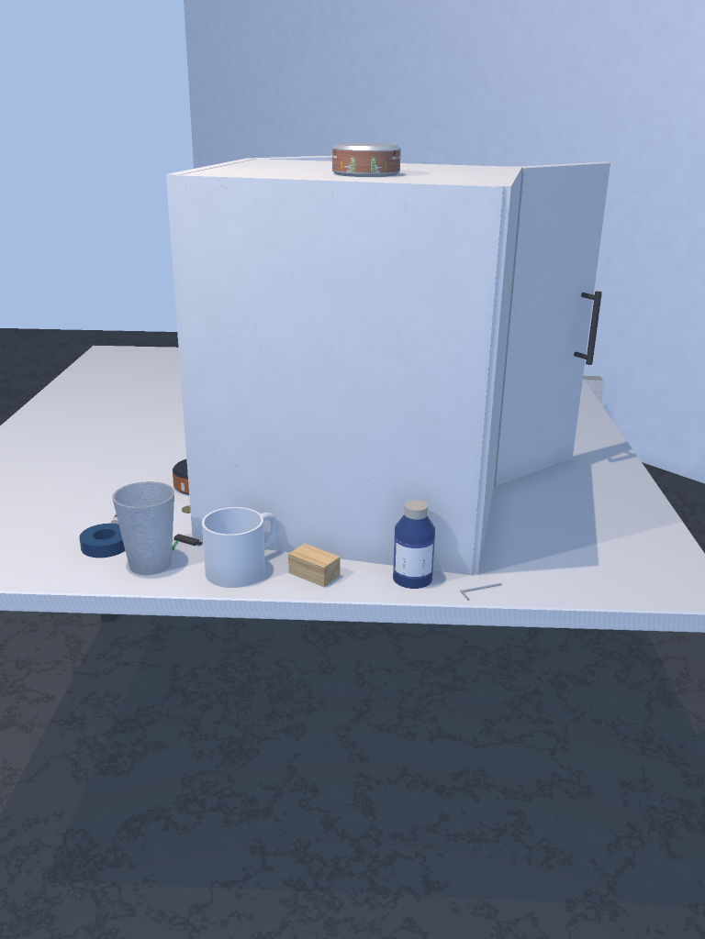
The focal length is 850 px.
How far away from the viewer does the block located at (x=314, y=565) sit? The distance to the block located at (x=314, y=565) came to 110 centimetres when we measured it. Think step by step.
Distance ≈ 110.0 cm (your figure)
Answer: 110.0 cm
